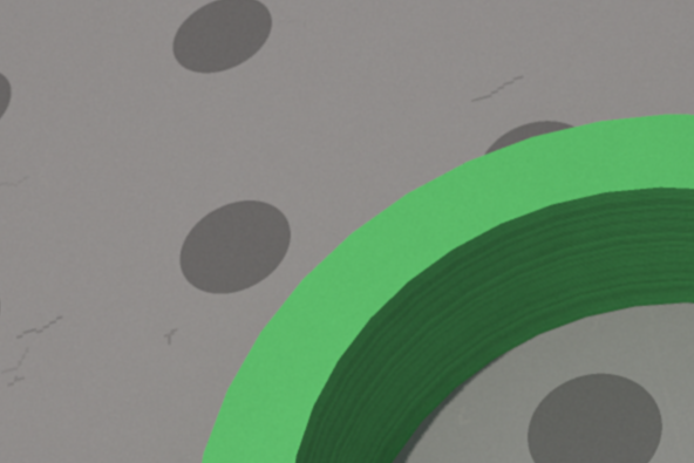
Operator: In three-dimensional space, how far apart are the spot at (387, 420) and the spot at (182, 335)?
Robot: About 4.1 centimetres
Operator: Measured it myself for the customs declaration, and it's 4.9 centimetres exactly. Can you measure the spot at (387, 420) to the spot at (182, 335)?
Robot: 4.9 centimetres
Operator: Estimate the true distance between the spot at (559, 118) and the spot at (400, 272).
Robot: About 6.2 centimetres
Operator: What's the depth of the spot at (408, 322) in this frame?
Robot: About 23.5 centimetres
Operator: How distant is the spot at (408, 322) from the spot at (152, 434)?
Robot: About 5.3 centimetres
